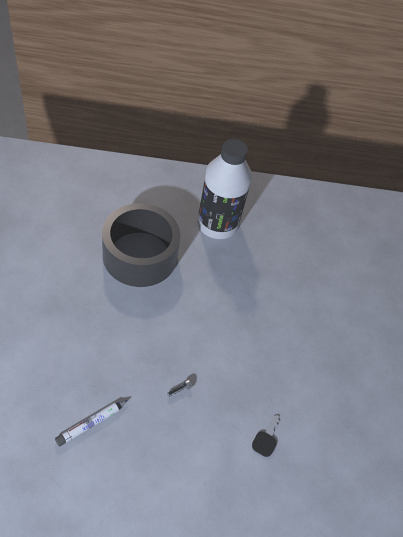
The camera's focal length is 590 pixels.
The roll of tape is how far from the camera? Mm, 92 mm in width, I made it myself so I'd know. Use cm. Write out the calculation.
Physical size: about 9.2 cm (from the question)
Endpoints: (102, 245), (179, 245)
Size in the image = 179 - 102 = 77 px
Depth = focal length * physical size / size in the image = 590 * 9.2 / 77 = 70.5 cm
